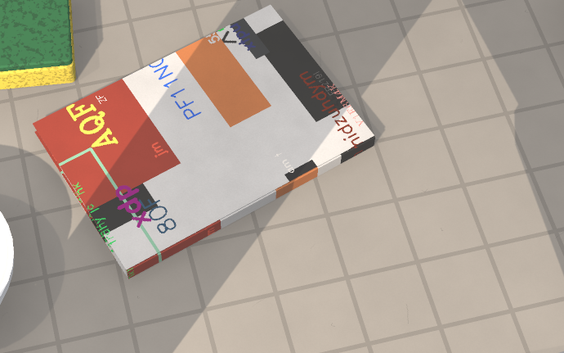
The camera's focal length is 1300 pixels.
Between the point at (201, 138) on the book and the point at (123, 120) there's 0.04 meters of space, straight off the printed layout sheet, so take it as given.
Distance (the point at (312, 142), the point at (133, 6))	0.13 meters.
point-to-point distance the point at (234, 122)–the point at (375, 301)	0.11 meters.
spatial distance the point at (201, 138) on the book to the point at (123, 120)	0.04 meters.
